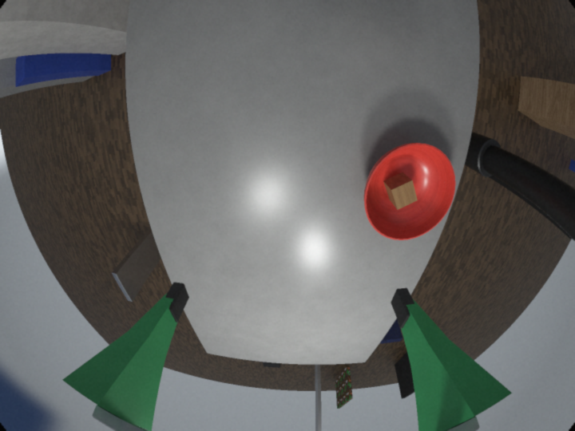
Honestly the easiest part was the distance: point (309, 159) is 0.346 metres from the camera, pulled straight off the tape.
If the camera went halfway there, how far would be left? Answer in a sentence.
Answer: It works out to 0.173 metres.
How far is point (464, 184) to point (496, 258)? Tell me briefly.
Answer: Straight line: 1.048 metres.
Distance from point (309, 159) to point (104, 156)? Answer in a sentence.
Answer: I get 1.513 metres.
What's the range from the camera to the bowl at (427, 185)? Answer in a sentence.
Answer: It's 0.341 metres away.
